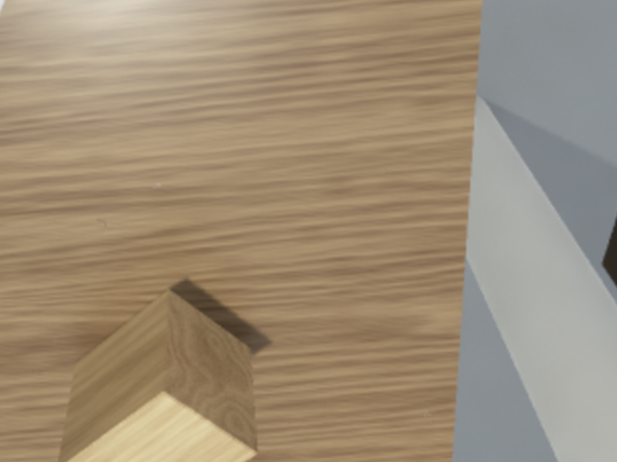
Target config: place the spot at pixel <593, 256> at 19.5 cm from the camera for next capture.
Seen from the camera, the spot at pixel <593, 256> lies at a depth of 107.4 cm.
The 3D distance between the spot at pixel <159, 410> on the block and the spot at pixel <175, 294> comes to 3.8 cm.
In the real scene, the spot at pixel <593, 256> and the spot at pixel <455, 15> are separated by 94.9 cm, point to point.
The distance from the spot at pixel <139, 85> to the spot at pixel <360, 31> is 5.5 cm.
